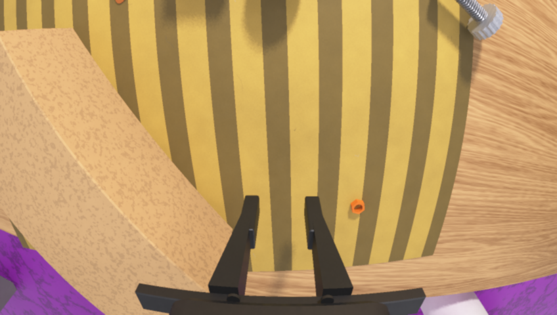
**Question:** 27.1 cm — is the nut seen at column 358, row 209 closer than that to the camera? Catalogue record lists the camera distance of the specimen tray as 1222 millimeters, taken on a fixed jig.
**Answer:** yes

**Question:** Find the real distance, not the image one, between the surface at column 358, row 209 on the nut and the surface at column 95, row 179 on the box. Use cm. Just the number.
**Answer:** 17.9

